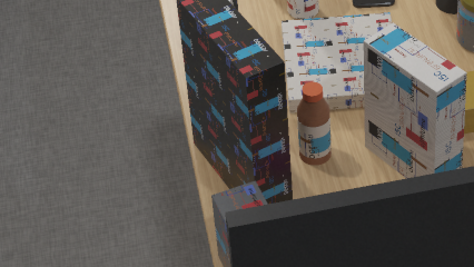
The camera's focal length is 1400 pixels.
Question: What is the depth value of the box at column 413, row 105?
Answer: 1.95 metres

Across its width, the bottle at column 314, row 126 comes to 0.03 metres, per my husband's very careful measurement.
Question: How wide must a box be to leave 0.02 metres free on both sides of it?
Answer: 0.07 metres

